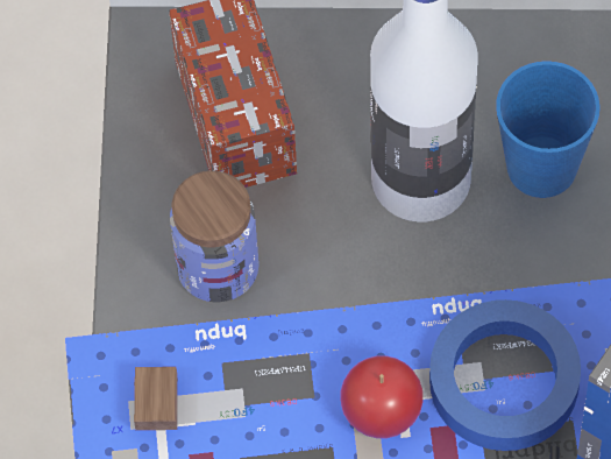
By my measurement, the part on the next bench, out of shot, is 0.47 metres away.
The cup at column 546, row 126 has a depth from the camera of 2.34 metres.
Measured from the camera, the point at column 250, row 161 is 2.31 metres away.
